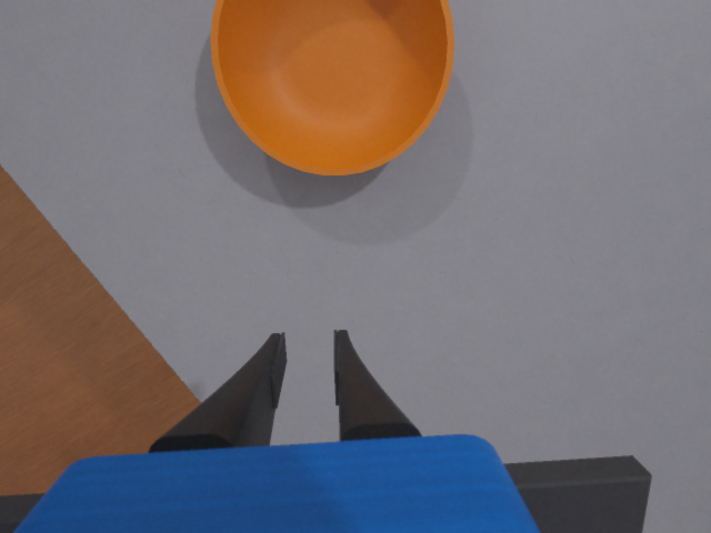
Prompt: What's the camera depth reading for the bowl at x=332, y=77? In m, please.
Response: Seen from the camera, the bowl at x=332, y=77 lies at a depth of 0.215m.

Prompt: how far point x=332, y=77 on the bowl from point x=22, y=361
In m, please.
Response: Taking depth into account, point x=332, y=77 on the bowl and point x=22, y=361 are 1.244m apart.

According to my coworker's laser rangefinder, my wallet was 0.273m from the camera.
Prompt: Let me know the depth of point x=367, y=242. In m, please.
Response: The camera sees point x=367, y=242 at a depth of 0.242m.

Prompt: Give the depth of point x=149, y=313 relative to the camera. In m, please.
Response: Seen from the camera, point x=149, y=313 lies at a depth of 0.255m.

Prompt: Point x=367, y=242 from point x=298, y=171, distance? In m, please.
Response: The segment joining point x=367, y=242 and point x=298, y=171 has a length of 0.053m.

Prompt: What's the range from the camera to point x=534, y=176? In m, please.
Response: Seen from the camera, point x=534, y=176 lies at a depth of 0.232m.

